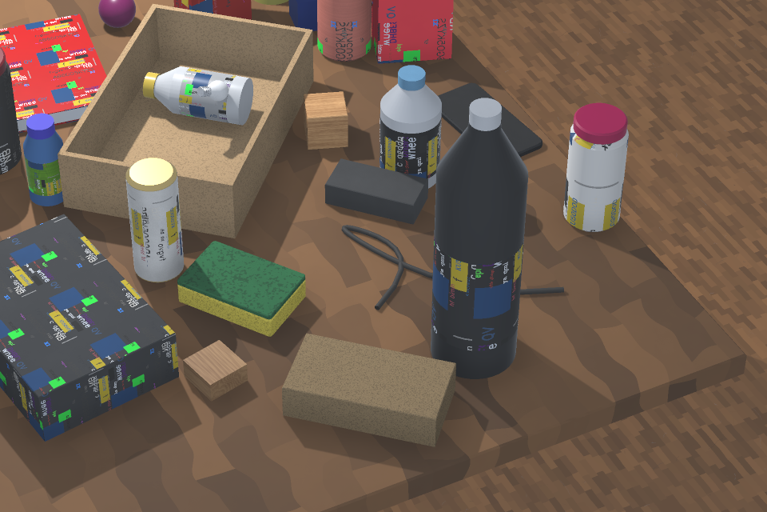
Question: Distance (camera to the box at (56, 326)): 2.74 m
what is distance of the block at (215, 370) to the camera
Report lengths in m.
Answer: 2.75 m.

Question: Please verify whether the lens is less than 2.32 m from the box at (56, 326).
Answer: No.

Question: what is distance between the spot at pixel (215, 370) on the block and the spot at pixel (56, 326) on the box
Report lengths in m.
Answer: 0.23 m.

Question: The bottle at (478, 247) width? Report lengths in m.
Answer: 0.12 m.

